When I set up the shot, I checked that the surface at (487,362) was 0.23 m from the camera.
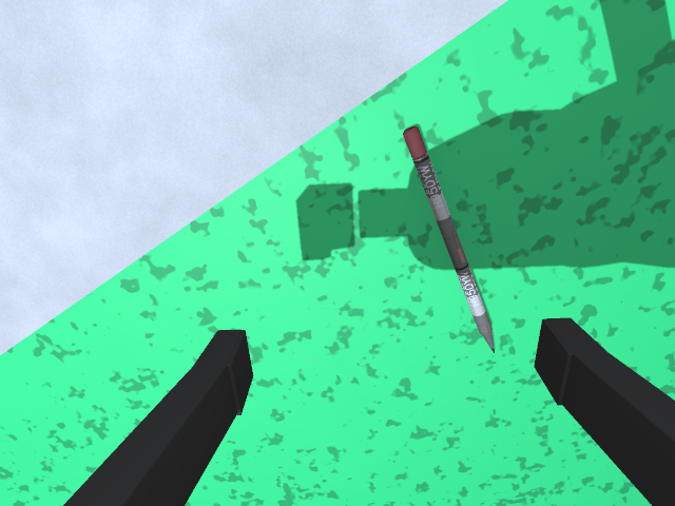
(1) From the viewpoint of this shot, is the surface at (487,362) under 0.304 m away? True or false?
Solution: true
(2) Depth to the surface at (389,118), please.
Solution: roughly 0.178 m
